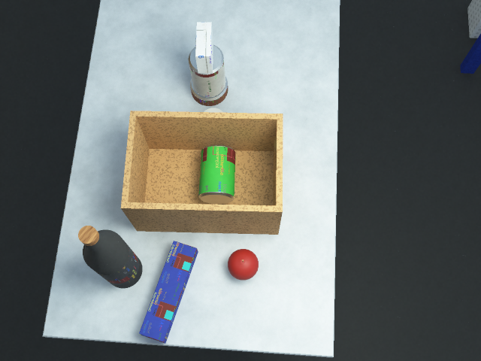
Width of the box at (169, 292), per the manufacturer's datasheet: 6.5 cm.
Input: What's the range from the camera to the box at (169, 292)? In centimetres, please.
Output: About 140.4 cm
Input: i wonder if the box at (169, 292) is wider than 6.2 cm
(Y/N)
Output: Y
